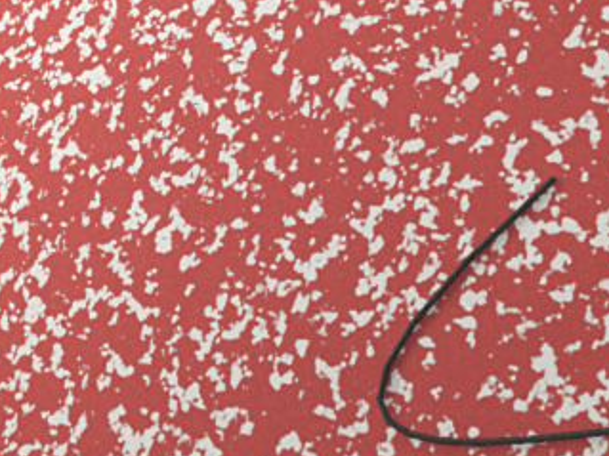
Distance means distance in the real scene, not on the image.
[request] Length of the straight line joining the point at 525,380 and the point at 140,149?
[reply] 27 centimeters
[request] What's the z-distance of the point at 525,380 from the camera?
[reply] 36.3 centimeters
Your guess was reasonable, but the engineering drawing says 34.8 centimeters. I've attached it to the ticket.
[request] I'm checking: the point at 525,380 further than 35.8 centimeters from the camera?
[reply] No
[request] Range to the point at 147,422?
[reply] 44.5 centimeters
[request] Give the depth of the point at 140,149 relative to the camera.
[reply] 50.2 centimeters
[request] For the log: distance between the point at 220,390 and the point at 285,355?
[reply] 3.9 centimeters
